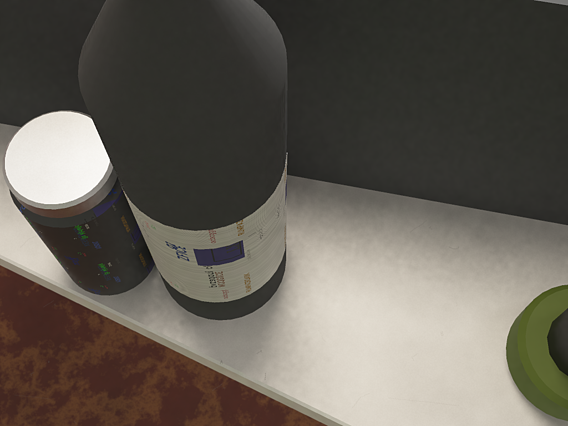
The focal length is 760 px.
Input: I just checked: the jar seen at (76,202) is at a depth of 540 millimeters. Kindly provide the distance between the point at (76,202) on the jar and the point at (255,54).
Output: Approx. 202 millimeters.
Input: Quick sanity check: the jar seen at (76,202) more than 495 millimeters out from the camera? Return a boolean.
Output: True
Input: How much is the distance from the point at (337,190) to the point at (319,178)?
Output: Approx. 22 millimeters.
